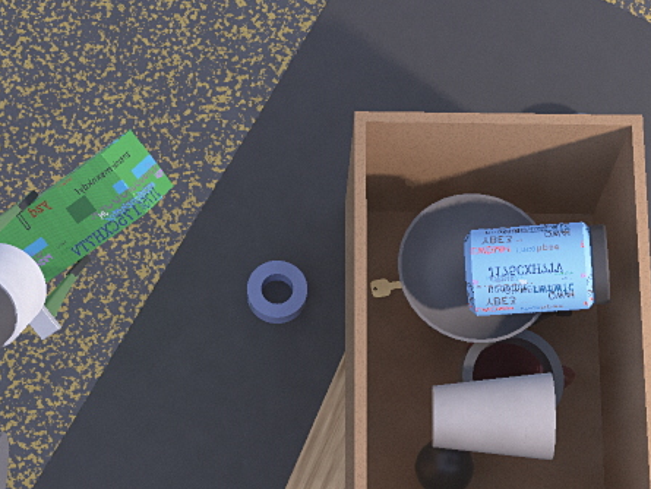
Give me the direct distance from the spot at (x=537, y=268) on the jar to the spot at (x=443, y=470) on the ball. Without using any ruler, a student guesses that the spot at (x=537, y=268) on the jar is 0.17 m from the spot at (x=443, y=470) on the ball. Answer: 0.23 m.
